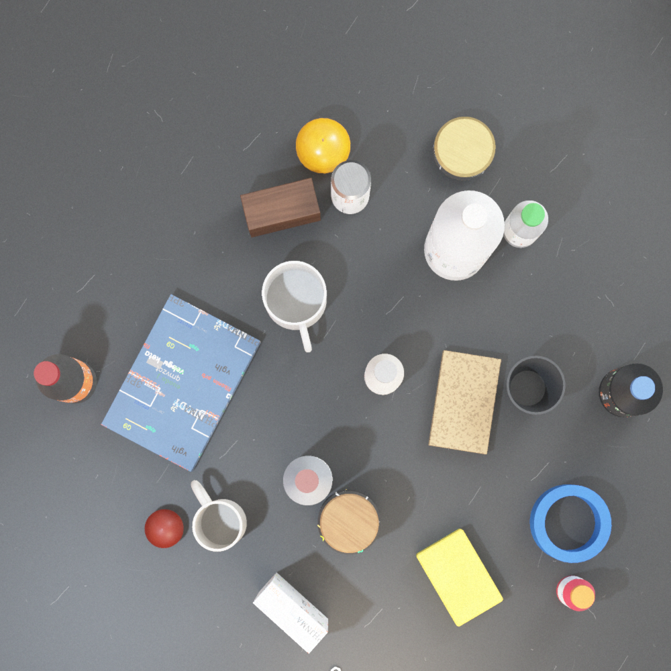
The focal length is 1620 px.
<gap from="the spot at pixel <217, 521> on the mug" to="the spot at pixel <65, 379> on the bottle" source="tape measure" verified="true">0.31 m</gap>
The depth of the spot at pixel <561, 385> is 2.14 m.
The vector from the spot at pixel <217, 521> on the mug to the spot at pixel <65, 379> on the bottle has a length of 0.31 m.
